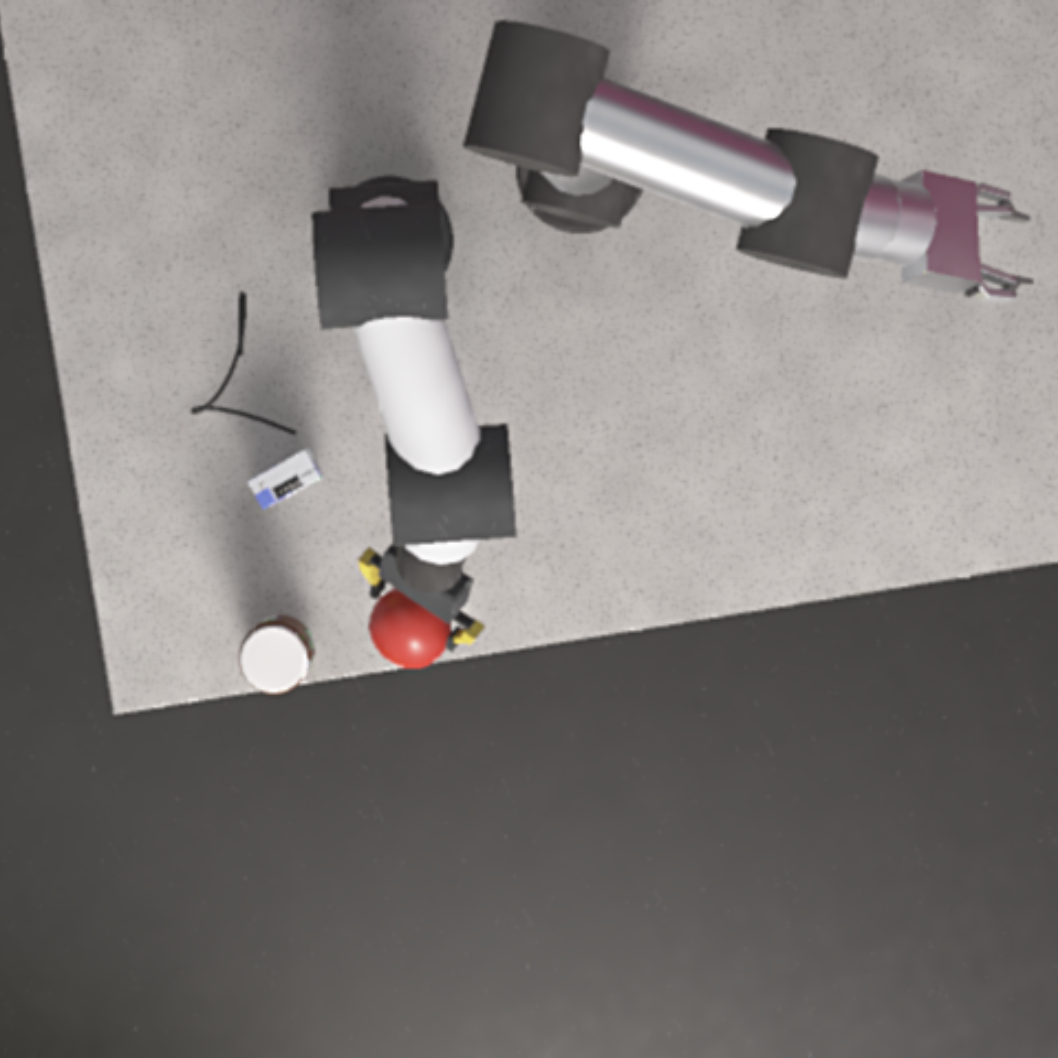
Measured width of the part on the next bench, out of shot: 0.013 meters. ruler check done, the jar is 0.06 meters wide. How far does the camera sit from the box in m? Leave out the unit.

2.61

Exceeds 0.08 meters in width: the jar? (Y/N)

N

